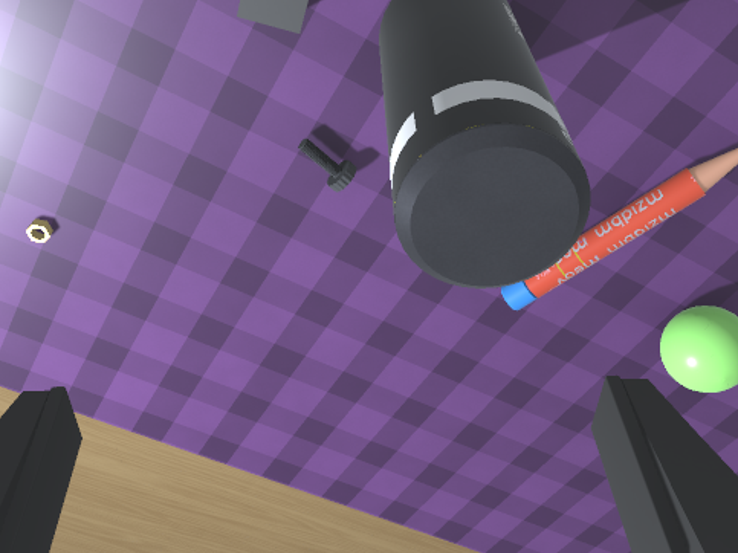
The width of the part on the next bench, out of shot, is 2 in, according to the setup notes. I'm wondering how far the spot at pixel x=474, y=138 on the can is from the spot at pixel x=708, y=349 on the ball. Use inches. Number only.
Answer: 9.2
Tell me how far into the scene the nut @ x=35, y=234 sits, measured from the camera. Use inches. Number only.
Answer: 14.7
